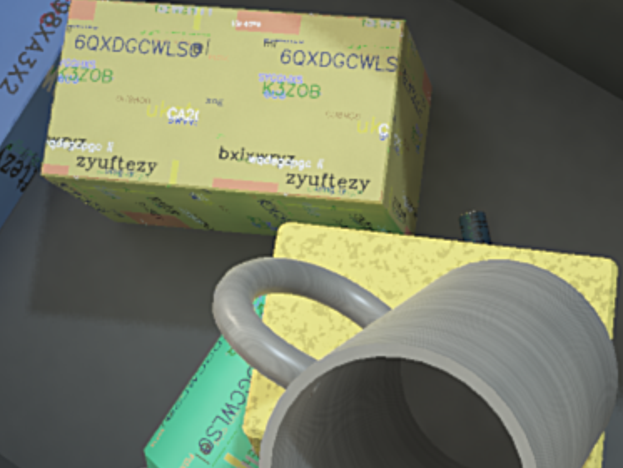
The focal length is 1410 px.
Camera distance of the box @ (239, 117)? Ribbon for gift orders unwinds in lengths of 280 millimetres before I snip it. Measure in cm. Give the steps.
Physical size ≈ 13.4 cm
Edge pixels: (52, 108), (425, 133)
Apparent size = sqrt((425 - 52)^2 + (133 - 108)^2) = 374 px
Depth = focal length * physical size / apparent size = 1410 * 13.4 / 374 = 50.5 cm
